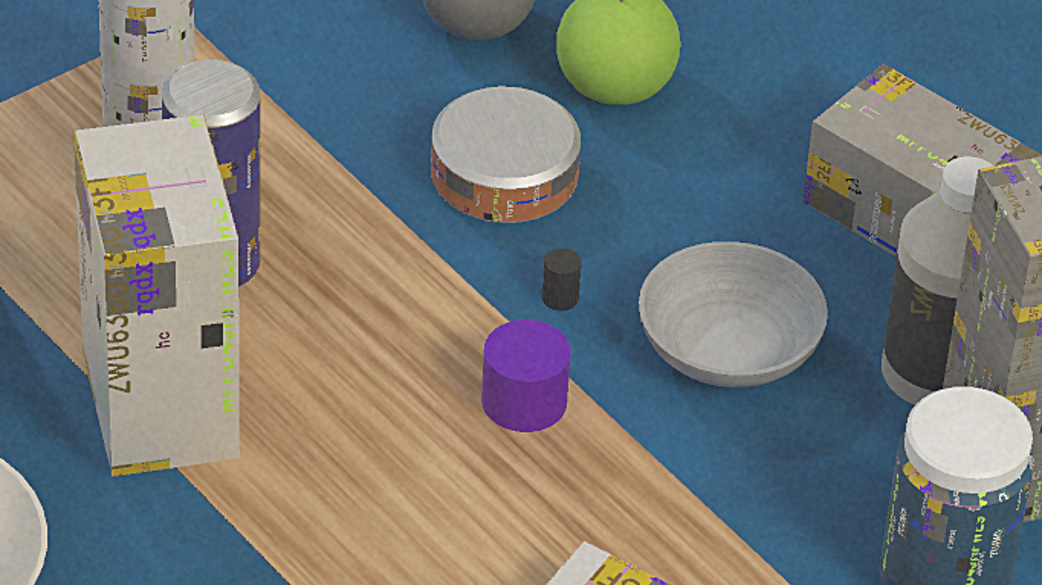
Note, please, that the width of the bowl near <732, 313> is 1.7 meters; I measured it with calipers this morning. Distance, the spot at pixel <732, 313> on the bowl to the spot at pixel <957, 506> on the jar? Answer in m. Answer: 0.3 meters.
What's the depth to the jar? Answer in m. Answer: 2.3 meters.
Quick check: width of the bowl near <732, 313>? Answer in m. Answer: It looks closer to 0.1 meters, so I'd double-check that 1.7 meters.
